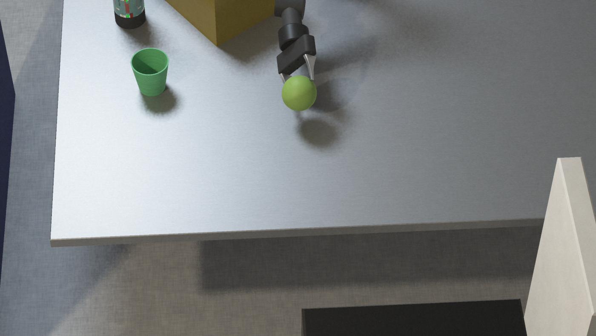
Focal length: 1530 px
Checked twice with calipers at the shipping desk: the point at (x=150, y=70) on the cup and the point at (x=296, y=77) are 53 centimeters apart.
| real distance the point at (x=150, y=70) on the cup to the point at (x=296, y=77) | 53 centimeters |
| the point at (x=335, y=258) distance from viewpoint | 573 centimeters |
